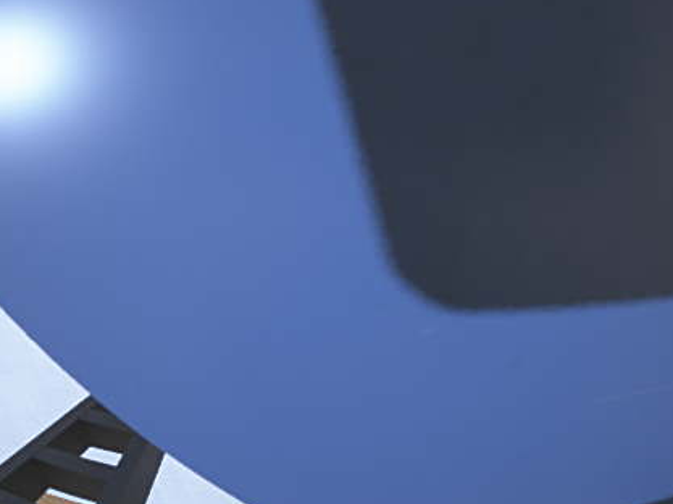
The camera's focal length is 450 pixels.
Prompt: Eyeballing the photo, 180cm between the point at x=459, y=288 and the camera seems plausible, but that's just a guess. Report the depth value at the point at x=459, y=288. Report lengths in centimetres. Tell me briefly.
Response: 2.9cm.

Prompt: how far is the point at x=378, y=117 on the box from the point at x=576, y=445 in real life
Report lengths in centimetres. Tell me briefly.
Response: I get 3.4cm.

